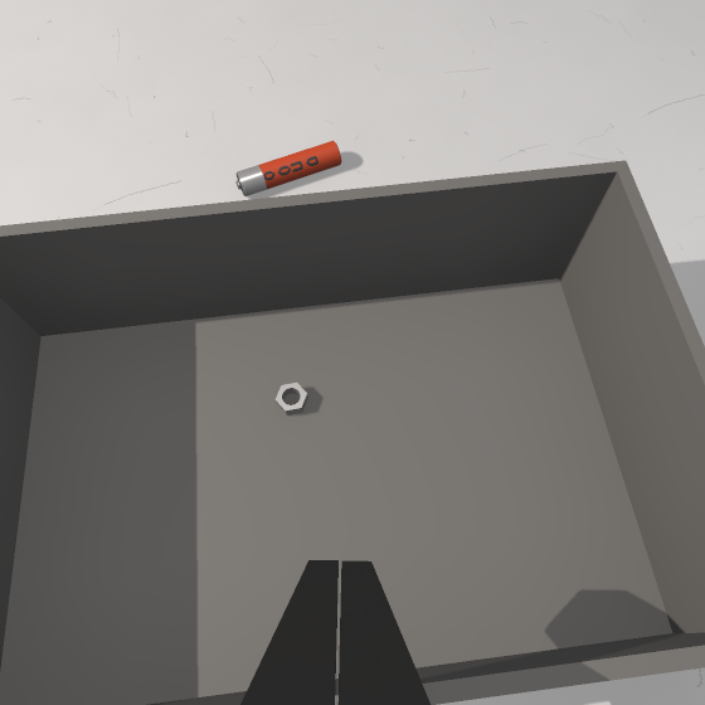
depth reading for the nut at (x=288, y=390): 207 millimeters.
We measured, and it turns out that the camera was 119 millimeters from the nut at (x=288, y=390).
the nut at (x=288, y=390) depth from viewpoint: 119 millimeters.
